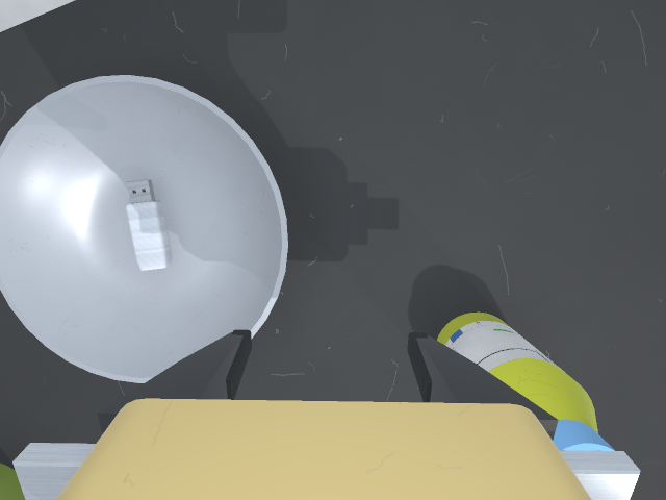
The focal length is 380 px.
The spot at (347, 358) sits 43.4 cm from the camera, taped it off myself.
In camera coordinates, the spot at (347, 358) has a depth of 43.4 cm.
